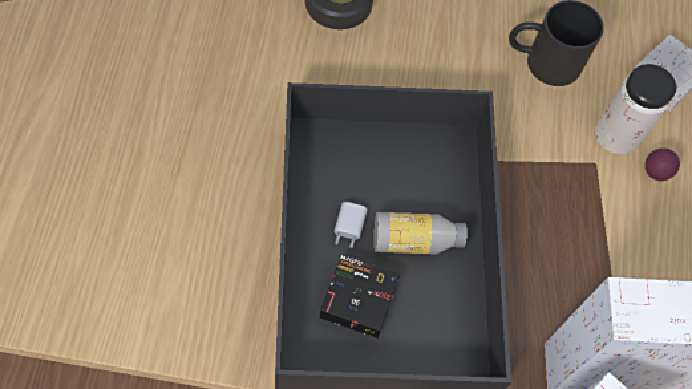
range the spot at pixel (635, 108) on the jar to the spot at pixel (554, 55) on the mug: 13.9 centimeters
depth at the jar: 104.1 centimeters
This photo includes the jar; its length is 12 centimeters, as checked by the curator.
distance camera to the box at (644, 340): 78.4 centimeters
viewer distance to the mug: 108.4 centimeters
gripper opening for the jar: 5.6 centimeters
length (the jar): 12 centimeters
